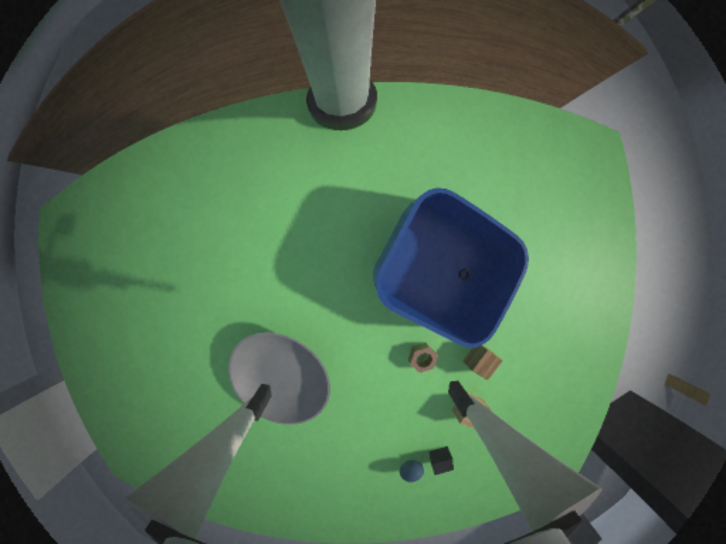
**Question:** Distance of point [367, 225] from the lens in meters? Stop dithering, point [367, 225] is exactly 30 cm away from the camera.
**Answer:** 0.3

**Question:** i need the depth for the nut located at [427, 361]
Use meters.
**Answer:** 0.311

